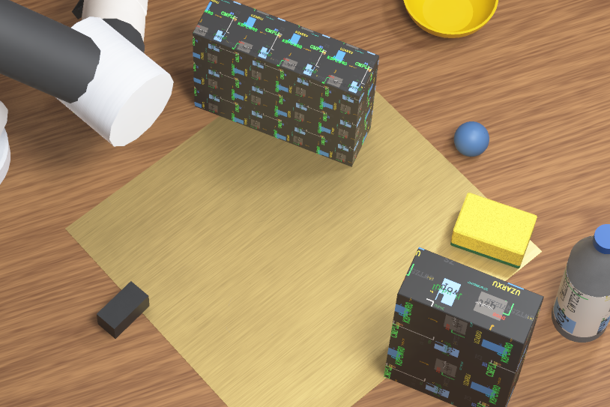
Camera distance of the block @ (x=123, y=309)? Around 232 cm
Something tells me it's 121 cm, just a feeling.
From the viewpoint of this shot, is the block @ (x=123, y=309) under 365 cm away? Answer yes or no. Yes
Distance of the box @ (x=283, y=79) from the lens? Around 234 cm
